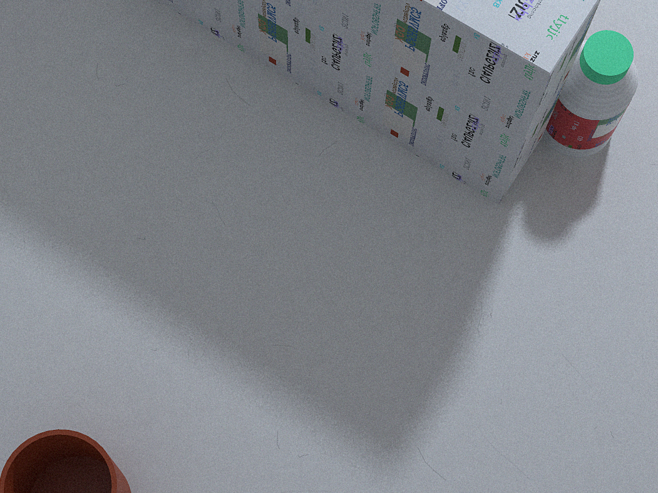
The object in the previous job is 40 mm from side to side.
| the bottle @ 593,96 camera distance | 869 mm. |
